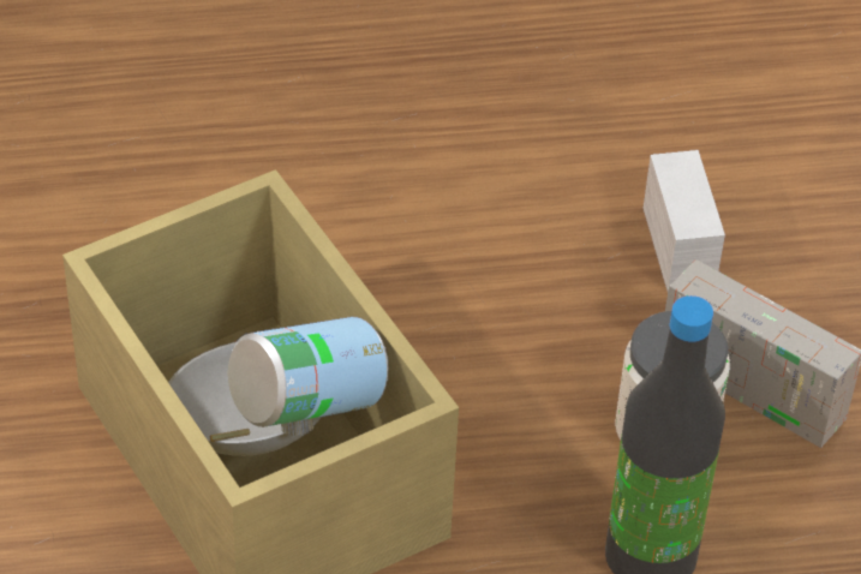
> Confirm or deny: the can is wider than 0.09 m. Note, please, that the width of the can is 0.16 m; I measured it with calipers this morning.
yes
